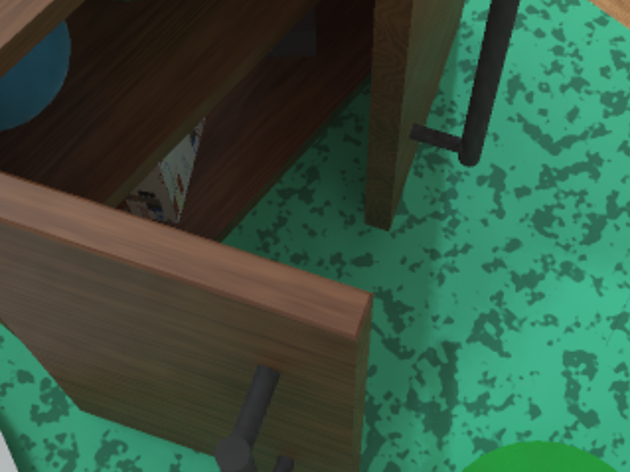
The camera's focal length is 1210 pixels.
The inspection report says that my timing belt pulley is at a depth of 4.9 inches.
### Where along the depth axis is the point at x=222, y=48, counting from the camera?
The distance between the lens and the point at x=222, y=48 is 20.2 inches.

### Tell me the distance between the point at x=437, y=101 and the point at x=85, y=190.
The Euclidean distance from the point at x=437, y=101 to the point at x=85, y=190 measures 9.6 inches.

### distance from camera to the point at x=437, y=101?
The camera is separated from the point at x=437, y=101 by 26.3 inches.

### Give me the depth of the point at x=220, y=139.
Along the camera's viewing axis, the point at x=220, y=139 is 25.5 inches out.

